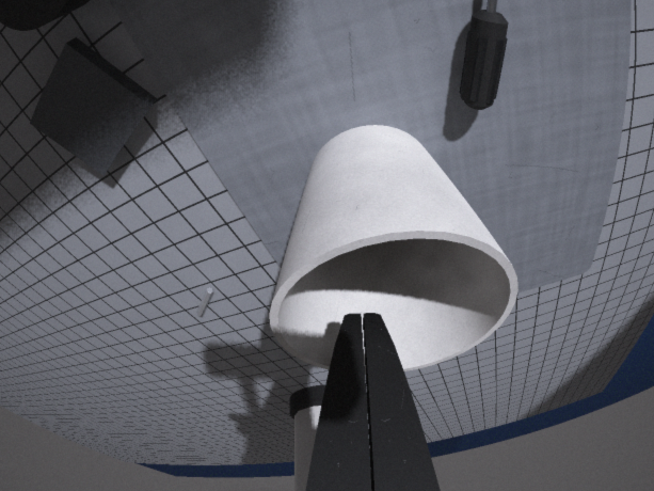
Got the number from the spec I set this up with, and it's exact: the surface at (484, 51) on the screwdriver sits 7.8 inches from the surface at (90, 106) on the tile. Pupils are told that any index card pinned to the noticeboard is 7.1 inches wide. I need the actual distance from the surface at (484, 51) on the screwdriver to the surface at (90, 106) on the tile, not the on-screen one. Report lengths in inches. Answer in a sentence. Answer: The segment joining the surface at (484, 51) on the screwdriver and the surface at (90, 106) on the tile has a length of 7.8 inches.
